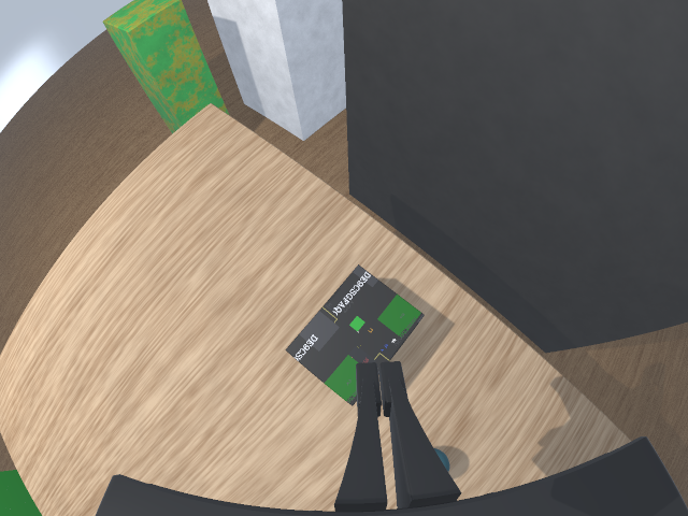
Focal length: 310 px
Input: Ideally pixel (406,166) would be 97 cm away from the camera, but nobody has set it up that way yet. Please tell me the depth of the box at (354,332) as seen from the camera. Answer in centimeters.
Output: 27 cm
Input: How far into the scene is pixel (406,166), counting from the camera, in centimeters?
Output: 81 cm
